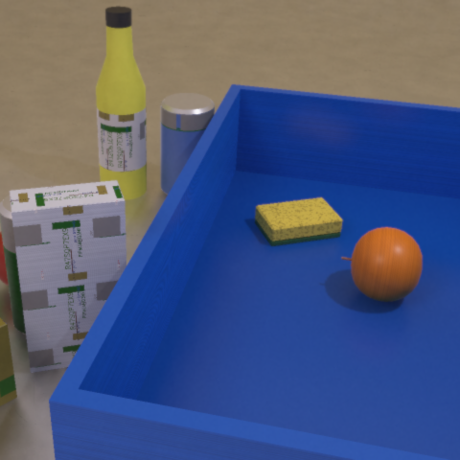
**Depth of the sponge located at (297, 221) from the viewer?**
I'd estimate 83.8cm.

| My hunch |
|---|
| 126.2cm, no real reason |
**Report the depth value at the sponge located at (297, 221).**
83.8cm or so.

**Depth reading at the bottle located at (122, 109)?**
86.7cm.

